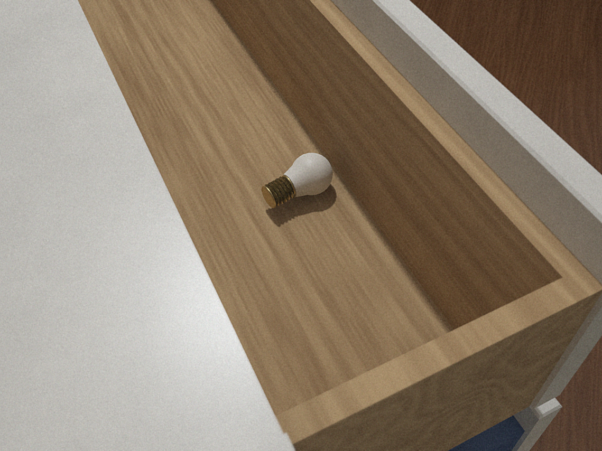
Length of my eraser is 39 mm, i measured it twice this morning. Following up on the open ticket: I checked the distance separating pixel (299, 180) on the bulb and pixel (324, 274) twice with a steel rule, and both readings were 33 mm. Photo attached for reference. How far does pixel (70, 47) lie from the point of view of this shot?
132 mm

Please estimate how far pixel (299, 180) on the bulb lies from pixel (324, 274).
33 mm

